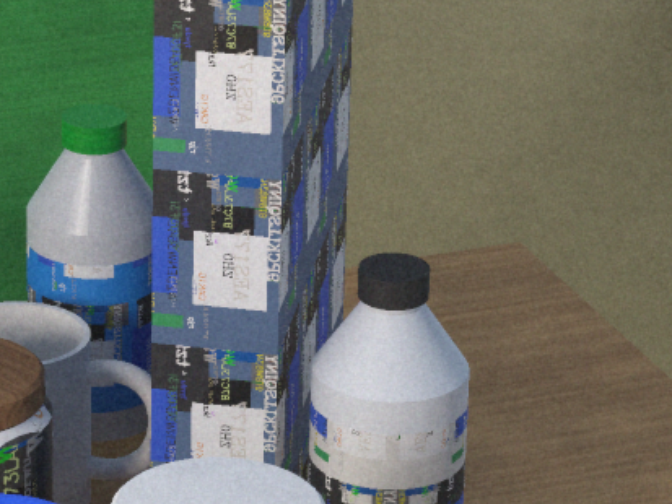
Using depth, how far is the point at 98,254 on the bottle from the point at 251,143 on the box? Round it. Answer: 0.2 meters
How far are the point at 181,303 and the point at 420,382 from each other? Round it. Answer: 0.1 meters
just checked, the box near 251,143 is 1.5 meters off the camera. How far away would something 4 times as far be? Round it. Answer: 6 meters
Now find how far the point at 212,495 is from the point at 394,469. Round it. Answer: 0.2 meters
